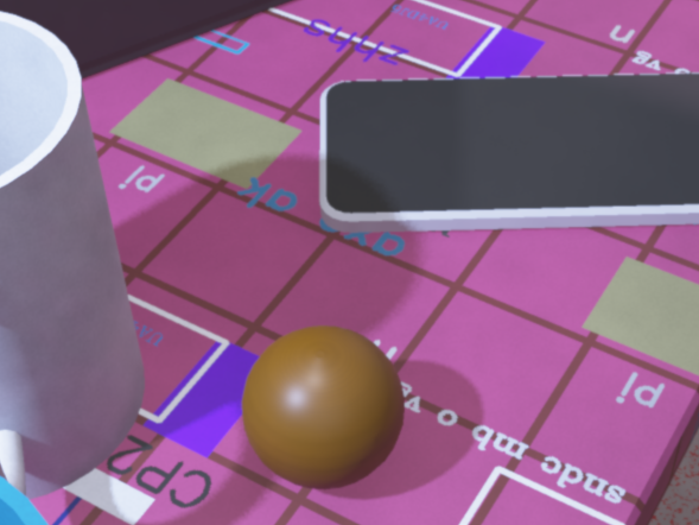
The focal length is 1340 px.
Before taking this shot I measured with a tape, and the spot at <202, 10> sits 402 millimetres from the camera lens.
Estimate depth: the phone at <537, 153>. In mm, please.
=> 360 mm from the camera.
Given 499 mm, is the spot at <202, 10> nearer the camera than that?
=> Yep.
